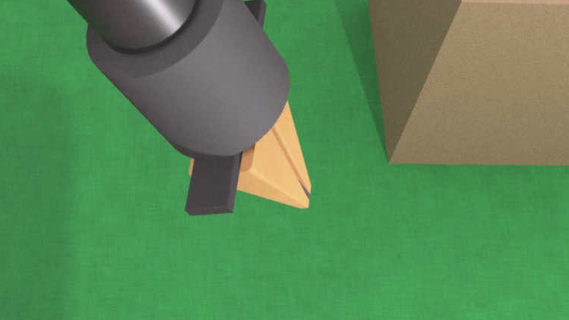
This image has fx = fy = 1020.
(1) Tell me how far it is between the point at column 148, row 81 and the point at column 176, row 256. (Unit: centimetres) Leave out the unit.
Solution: 137.3
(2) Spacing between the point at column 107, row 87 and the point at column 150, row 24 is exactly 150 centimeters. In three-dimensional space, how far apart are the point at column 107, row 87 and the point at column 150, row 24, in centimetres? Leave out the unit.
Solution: 150
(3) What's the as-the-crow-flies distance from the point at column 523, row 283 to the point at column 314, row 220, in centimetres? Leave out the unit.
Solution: 36.1
